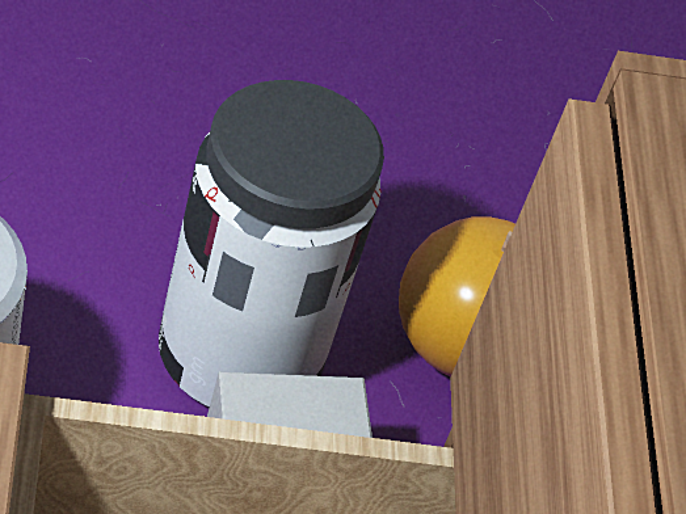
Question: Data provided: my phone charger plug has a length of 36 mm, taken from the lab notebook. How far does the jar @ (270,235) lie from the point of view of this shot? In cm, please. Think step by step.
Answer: Actual span ≈ 11.8 cm
Opposite edges: (246, 371), (308, 82)
Apparent span = √((308 - 246)² + (371 - 82)²) = 296 px
Focal length ≈ 1930 px
Depth = focal length · actual span / apparent span = 1930 · 11.8 / 296 = 76.9 cm
